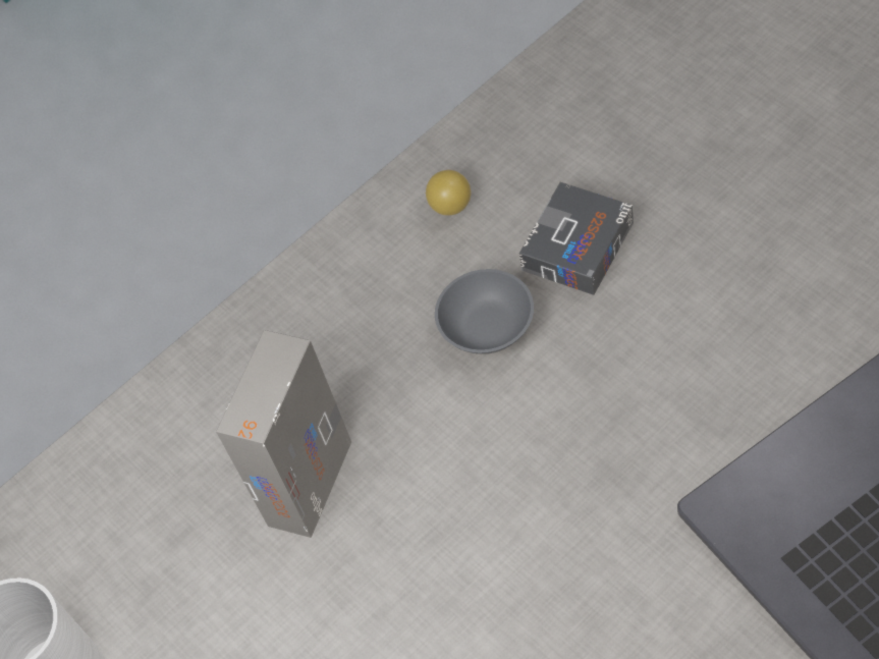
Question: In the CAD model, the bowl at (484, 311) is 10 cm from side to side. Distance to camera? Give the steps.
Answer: True size = 10.0 cm (your figure)
Edges: (435, 311), (533, 311)
Size in the image = 533 − 435 = 98 px
Focal length ≈ 1620 px
Depth = focal length × true size ÷ size in the image = 1620 × 10.0 ÷ 98 = 165.3 cm
